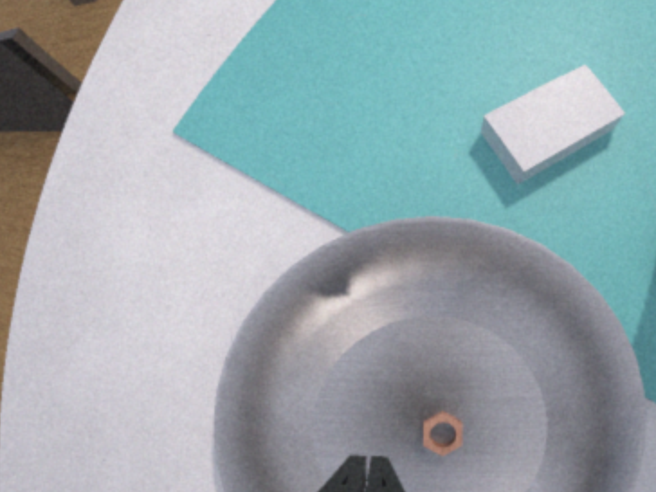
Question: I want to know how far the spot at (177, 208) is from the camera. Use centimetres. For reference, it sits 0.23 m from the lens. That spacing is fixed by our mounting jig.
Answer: 23

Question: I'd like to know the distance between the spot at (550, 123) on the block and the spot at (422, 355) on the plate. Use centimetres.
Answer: 11.6

